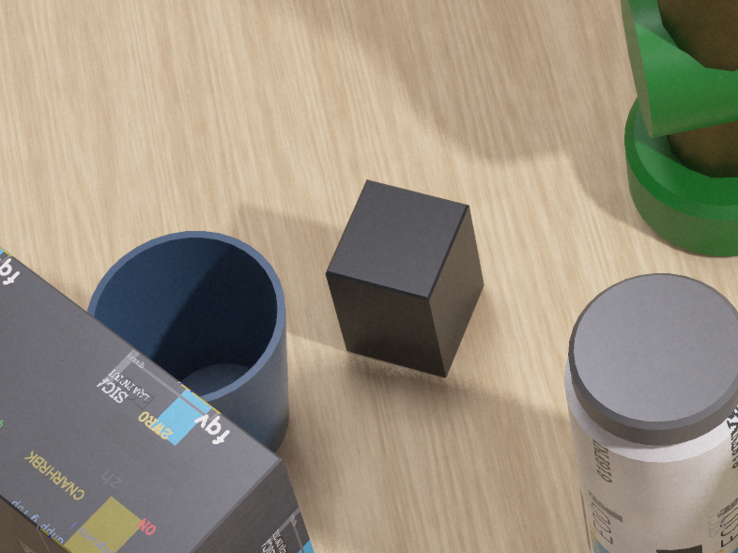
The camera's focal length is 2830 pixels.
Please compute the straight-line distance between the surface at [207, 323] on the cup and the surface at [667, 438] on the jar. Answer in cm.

23.5

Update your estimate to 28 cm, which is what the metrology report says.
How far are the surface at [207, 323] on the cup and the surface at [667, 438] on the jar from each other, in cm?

28

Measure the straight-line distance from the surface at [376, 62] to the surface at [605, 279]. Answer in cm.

17.3

